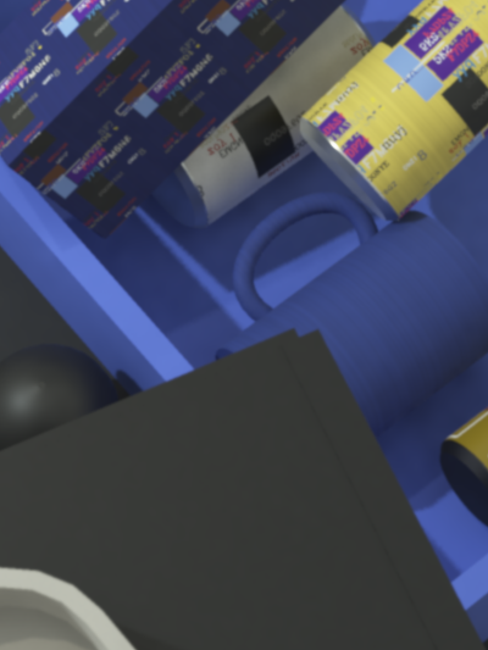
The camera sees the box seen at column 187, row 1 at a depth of 106.3 cm.
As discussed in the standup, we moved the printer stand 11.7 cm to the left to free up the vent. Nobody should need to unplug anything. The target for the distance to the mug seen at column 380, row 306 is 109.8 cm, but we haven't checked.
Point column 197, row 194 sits 115.3 cm from the camera.
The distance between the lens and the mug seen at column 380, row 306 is 109.4 cm.
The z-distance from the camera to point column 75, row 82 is 107.1 cm.
